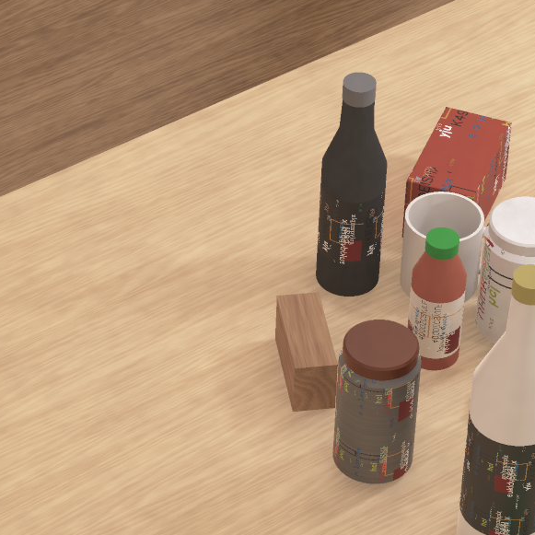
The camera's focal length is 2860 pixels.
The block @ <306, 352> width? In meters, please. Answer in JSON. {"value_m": 0.05}
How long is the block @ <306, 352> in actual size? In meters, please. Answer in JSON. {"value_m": 0.11}
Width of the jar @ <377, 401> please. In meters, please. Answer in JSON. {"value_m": 0.07}
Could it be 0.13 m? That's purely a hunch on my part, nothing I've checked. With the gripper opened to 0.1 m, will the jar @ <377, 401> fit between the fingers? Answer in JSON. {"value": true}
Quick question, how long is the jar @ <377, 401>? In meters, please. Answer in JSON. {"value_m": 0.15}
